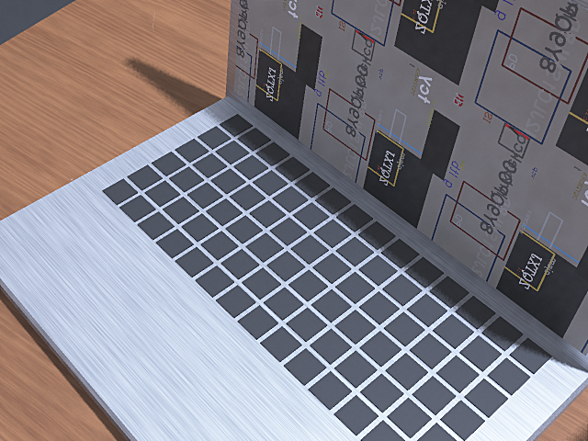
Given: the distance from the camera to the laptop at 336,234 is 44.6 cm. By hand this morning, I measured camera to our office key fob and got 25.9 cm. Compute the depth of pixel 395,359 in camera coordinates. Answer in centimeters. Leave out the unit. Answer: 39.4
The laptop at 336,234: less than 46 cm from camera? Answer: Yes
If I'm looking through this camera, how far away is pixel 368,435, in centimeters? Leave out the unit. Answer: 36.7
